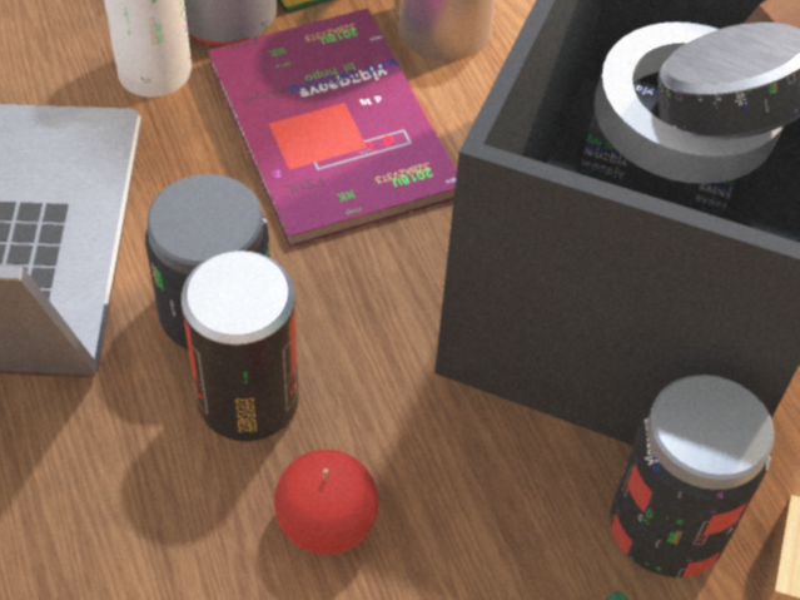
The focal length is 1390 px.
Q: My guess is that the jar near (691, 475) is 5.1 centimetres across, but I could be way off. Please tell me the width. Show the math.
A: Distance from the camera ≈ 75.2 cm
Endpoints: (633, 446), (748, 504)
Size in pixels = √((748 − 633)² + (504 − 446)²) = 129 px
Real size = distance from the camera × size in pixels / focal length = 75.2 × 129 / 1390 = 7.0 cm
